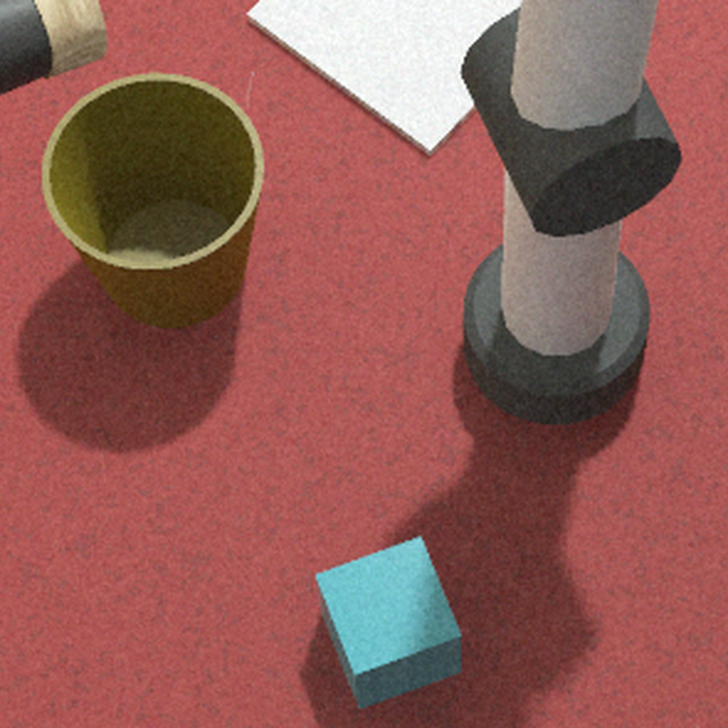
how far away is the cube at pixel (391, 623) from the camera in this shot About 94.6 cm
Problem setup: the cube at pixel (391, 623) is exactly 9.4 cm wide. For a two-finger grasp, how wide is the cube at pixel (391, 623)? 9.4 cm
